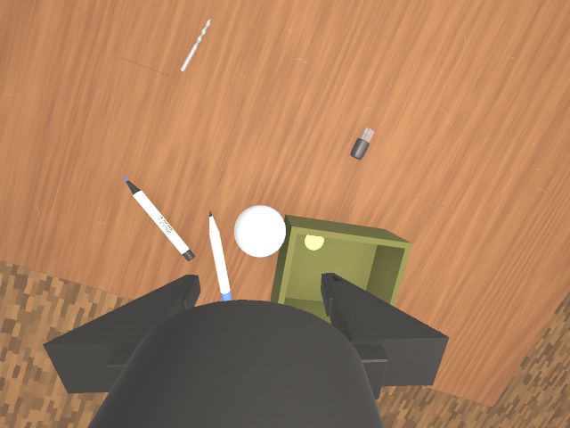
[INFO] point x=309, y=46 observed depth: 27.5 centimeters
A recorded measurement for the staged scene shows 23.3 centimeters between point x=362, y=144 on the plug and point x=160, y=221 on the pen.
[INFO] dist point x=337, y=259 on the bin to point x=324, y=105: 17.8 centimeters
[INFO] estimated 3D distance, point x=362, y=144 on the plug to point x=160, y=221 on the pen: 23.3 centimeters
